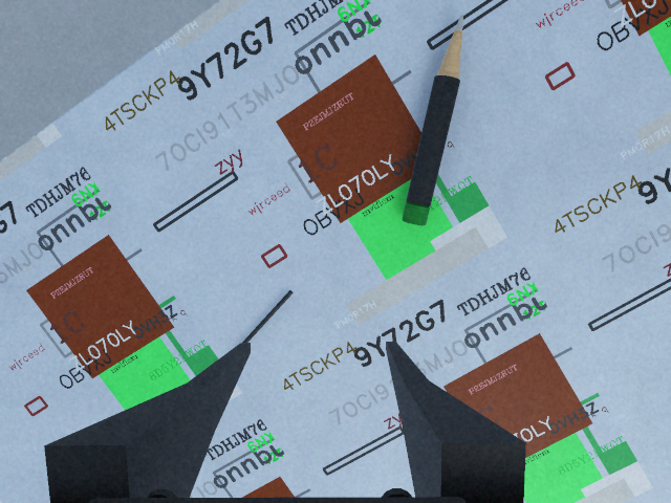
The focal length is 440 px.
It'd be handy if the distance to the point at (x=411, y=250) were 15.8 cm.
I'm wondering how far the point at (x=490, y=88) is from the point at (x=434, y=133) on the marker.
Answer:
~5.6 cm
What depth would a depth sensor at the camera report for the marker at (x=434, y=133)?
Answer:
~30.5 cm
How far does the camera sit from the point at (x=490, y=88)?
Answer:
~31.5 cm
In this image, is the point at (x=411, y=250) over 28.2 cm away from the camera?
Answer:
Yes
